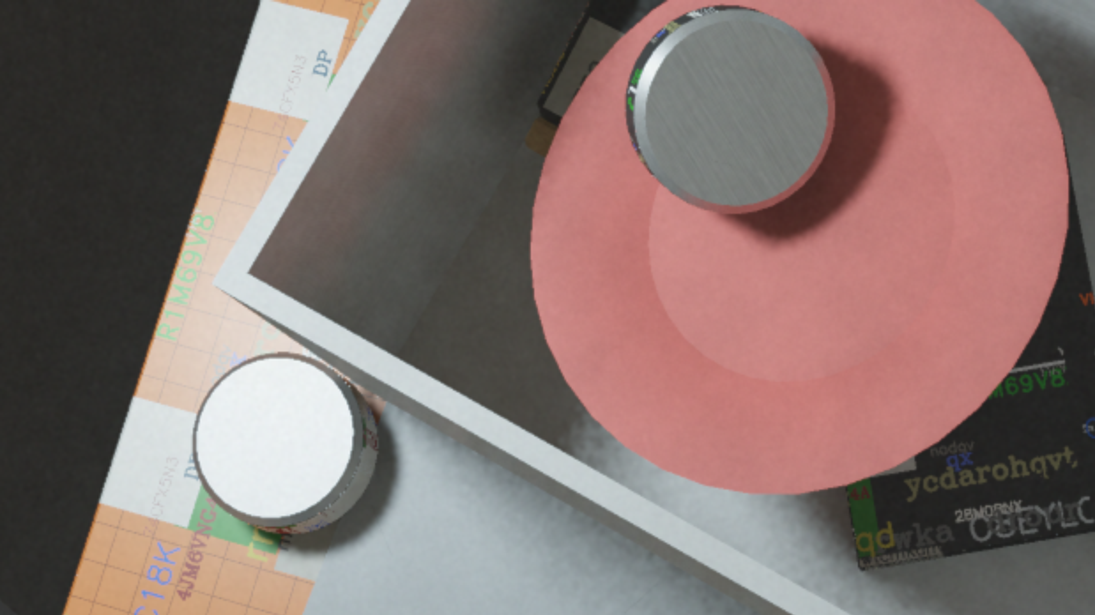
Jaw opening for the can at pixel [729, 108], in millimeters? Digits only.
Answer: 87
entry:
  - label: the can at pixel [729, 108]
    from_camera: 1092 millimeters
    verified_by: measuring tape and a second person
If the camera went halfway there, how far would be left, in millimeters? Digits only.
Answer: 546
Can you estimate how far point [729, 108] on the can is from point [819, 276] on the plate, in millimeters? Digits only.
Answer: 83
